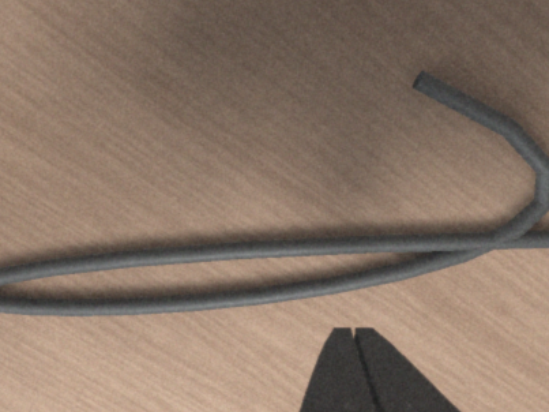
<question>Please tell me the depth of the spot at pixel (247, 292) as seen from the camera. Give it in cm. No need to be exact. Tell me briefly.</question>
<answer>Close to 15cm.</answer>
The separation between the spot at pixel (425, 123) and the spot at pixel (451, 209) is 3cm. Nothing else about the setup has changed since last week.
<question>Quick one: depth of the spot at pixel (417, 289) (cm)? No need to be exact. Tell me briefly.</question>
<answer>It's 15cm away.</answer>
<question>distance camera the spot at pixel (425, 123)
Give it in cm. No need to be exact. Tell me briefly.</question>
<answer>13cm from the camera.</answer>
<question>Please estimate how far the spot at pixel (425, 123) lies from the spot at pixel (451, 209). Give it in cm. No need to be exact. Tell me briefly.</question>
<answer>3cm</answer>
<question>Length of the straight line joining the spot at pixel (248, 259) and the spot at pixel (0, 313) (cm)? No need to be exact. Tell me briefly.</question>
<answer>It comes to 9cm.</answer>
